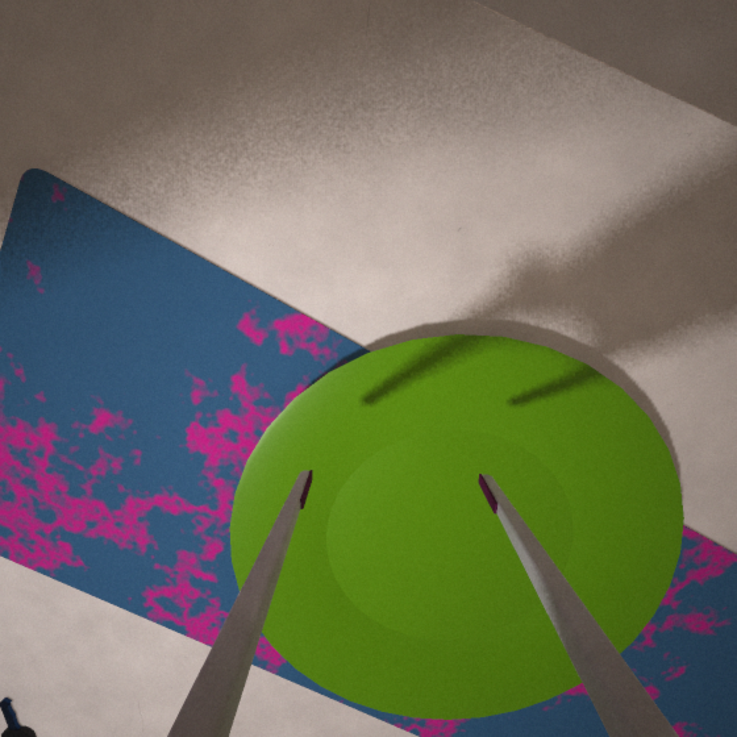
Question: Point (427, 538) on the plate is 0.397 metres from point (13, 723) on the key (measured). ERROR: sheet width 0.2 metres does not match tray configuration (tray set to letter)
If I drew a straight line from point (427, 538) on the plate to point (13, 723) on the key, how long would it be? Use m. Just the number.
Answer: 0.397

